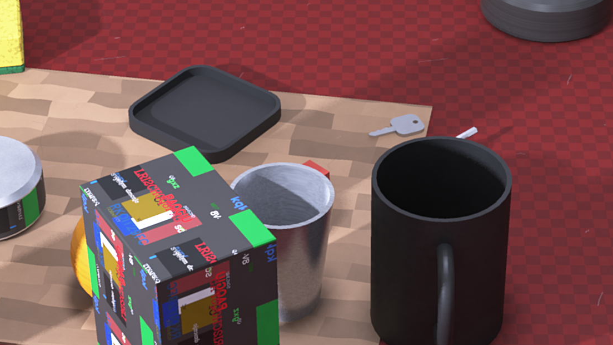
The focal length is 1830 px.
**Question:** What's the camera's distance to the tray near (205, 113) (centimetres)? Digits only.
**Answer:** 135.1

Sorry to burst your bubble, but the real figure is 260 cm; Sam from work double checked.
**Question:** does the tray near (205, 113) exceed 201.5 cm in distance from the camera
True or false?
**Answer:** True.

